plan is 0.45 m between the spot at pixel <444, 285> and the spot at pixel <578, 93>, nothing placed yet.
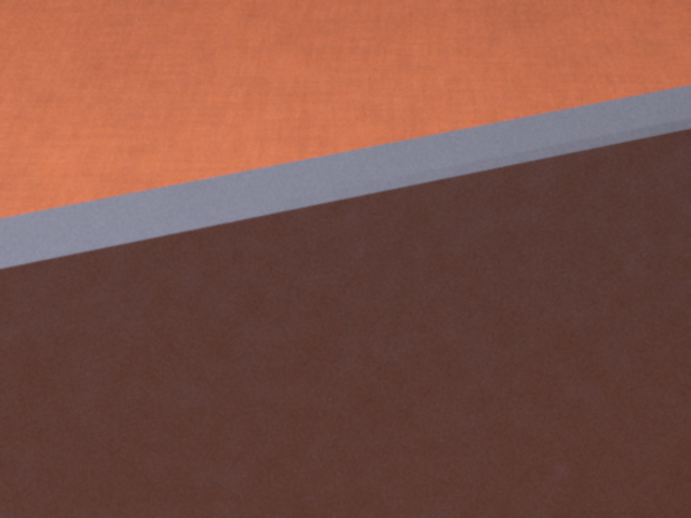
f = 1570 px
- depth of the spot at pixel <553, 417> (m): 0.256
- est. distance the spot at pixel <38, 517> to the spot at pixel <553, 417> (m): 0.085
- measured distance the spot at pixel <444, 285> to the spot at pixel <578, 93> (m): 0.525
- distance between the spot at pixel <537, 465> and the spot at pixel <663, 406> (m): 0.024
